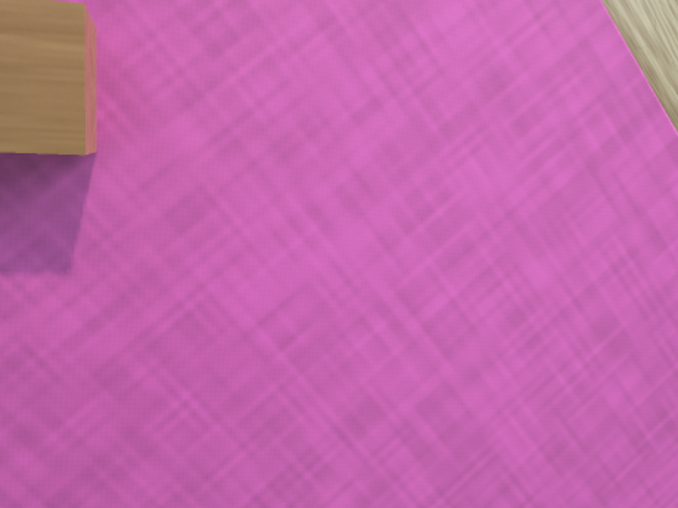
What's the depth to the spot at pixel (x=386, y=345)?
Measured from the camera, the spot at pixel (x=386, y=345) is 0.219m away.
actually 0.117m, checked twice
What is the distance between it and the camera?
The distance between the lens and the spot at pixel (x=386, y=345) is 0.117m.
